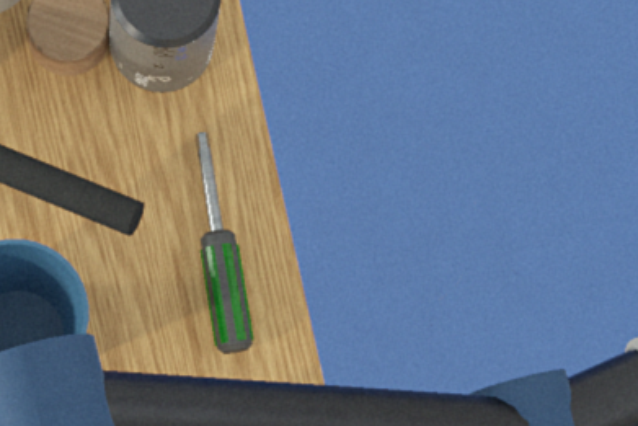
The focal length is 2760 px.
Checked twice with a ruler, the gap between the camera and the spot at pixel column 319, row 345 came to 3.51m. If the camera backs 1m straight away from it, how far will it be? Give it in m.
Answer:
4.51
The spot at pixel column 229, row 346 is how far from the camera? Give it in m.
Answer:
2.26
